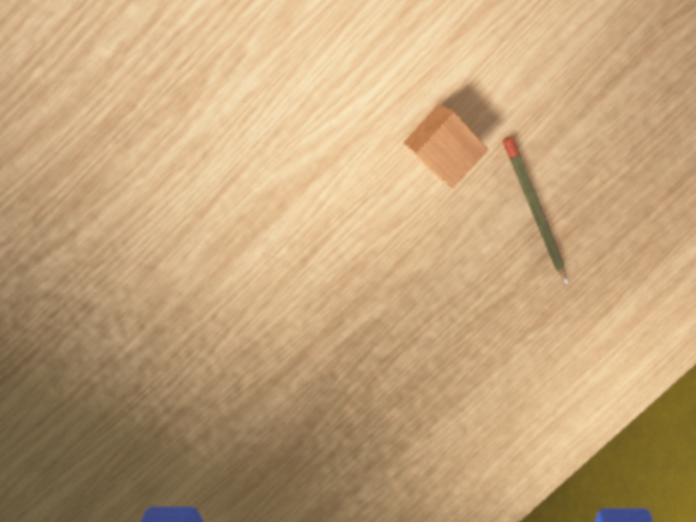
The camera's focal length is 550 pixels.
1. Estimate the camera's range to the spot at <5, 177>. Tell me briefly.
Roughly 0.367 metres from the viewpoint.
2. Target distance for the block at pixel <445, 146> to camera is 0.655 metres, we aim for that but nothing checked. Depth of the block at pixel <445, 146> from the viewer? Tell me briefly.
Around 0.359 metres.
